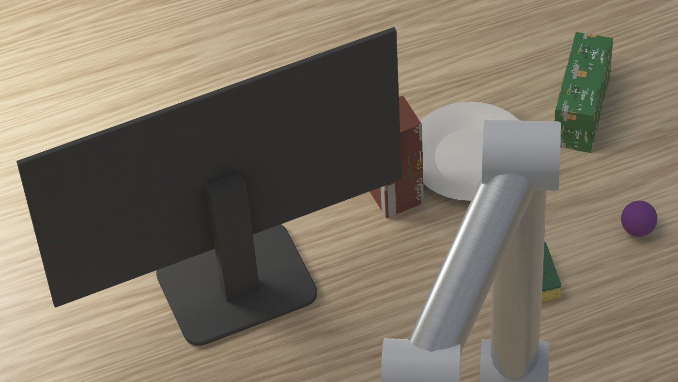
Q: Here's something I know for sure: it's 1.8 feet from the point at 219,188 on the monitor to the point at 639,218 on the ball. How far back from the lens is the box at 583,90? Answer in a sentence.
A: The depth is 9.6 feet.
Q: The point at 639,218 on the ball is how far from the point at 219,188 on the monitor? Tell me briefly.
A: 1.8 feet
